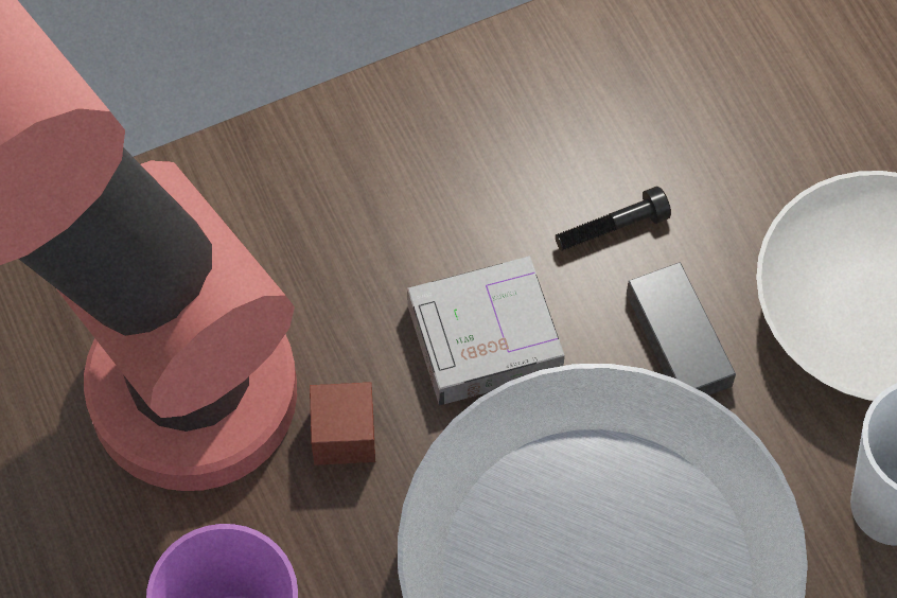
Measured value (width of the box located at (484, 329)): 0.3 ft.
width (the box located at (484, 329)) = 0.3 ft
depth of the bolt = 5.2 ft
